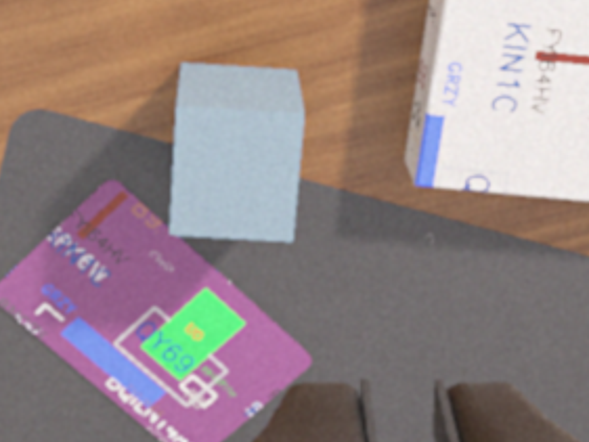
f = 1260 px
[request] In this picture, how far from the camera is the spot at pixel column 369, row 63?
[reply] 0.354 m
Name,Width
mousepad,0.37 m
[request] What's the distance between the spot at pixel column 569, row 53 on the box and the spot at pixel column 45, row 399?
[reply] 0.189 m
